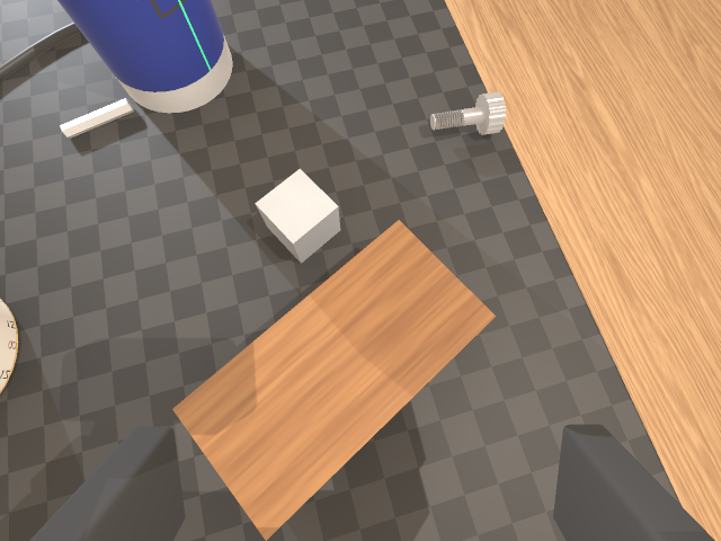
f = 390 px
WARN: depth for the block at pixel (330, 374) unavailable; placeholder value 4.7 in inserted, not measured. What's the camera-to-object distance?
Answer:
Measured from the camera, the block at pixel (330, 374) is 5.1 in away.
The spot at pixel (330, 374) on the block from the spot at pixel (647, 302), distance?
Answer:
A straight line from the spot at pixel (330, 374) on the block to the spot at pixel (647, 302) would be 43.2 in long.
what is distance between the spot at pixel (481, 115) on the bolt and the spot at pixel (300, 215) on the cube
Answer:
From the spot at pixel (481, 115) on the bolt to the spot at pixel (300, 215) on the cube it is 4.1 in.
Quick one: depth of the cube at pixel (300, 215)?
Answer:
The camera is separated from the cube at pixel (300, 215) by 6.4 in.
